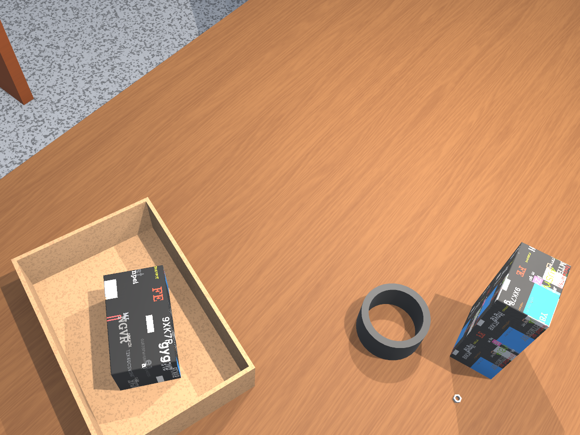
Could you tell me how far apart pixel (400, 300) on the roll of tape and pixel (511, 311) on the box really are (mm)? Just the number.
202
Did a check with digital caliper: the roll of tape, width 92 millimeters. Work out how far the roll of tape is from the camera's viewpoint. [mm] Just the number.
849
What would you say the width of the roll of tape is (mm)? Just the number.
92
